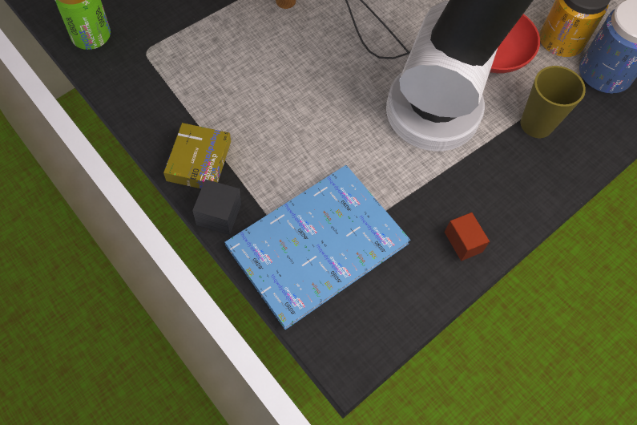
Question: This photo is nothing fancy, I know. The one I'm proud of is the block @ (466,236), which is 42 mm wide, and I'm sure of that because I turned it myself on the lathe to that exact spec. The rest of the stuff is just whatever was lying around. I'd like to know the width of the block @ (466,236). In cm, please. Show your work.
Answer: Real size ≈ 4.2 cm (as stated)
Answer: 4.2 cm
